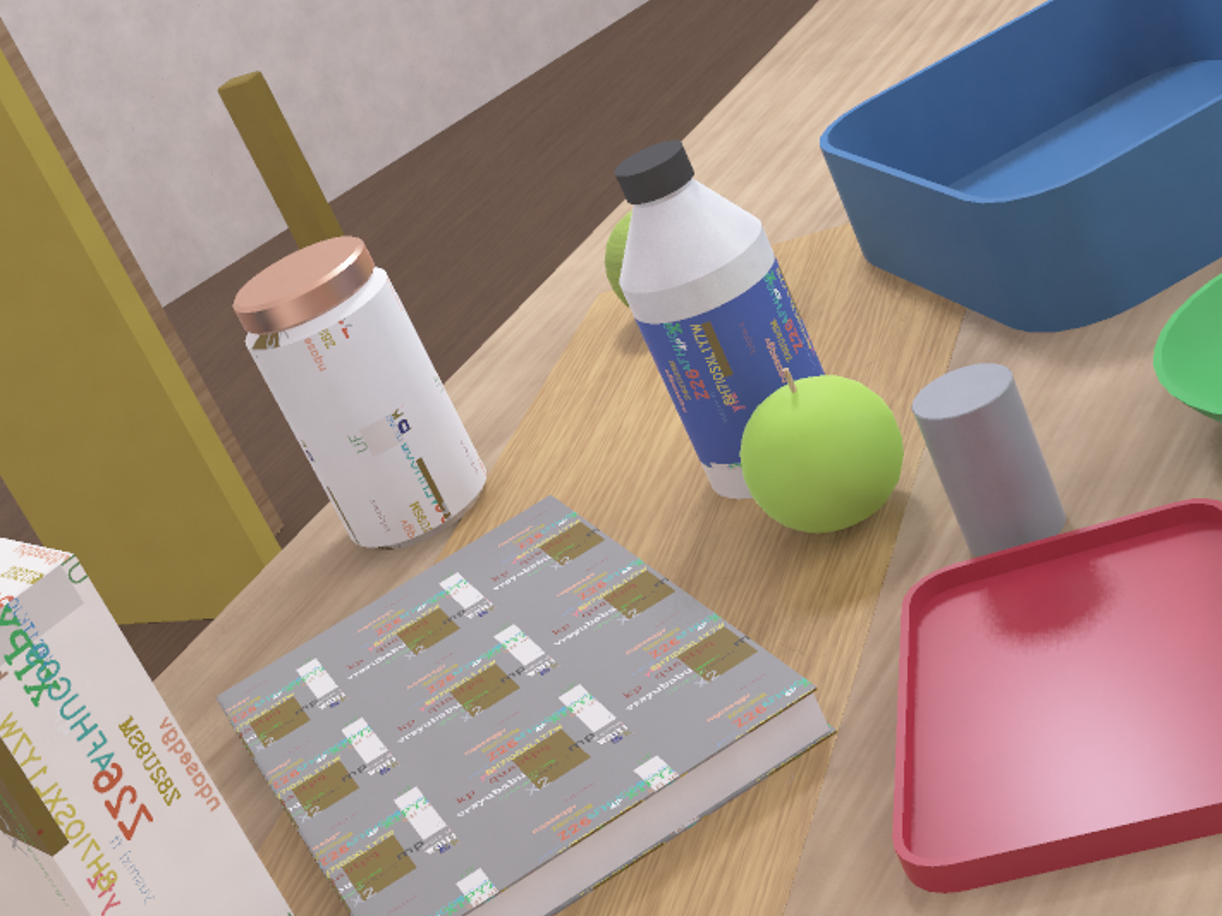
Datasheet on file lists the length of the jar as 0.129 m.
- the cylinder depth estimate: 0.653 m.
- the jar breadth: 0.062 m.
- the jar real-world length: 0.129 m.
